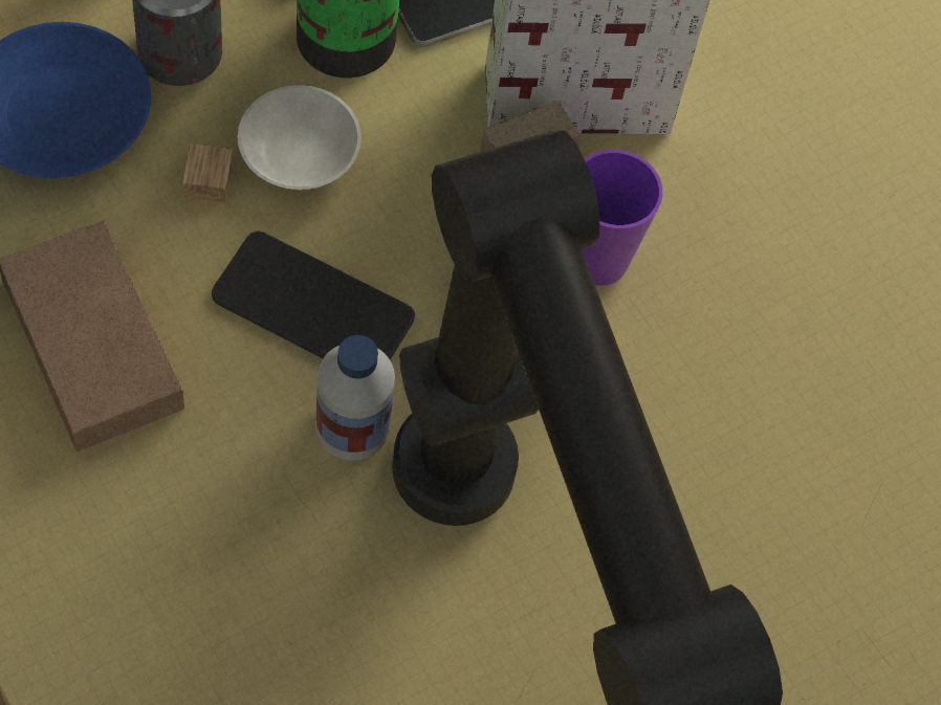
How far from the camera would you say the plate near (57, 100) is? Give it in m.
1.85 metres
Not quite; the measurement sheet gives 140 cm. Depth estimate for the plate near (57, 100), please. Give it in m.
1.4 metres
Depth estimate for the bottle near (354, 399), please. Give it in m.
1.22 metres
